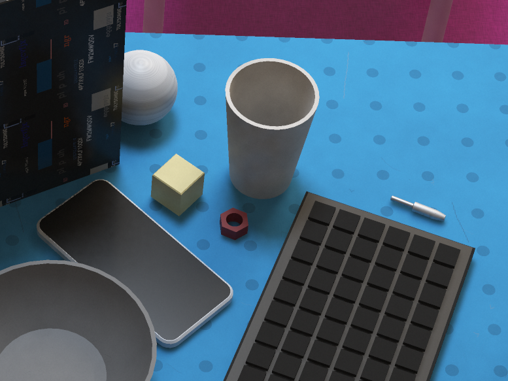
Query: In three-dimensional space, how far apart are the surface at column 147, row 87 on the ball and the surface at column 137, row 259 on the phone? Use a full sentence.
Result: The 3D distance between the surface at column 147, row 87 on the ball and the surface at column 137, row 259 on the phone comes to 13 cm.
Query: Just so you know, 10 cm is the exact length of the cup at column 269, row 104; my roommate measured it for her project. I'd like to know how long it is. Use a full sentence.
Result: The longest visible dimension of the cup at column 269, row 104 is 10 cm.
